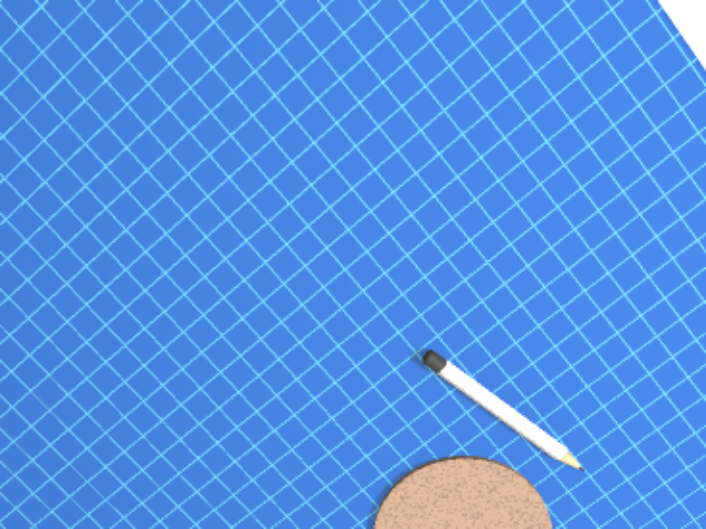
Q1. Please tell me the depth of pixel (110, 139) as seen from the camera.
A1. 37.4 centimetres

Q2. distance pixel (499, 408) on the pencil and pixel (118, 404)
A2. 19.4 centimetres

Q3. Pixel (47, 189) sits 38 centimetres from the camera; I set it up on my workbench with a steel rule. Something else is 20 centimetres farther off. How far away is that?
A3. 58 centimetres

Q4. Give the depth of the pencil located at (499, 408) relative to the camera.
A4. 38.9 centimetres

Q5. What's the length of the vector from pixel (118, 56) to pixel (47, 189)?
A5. 7.2 centimetres

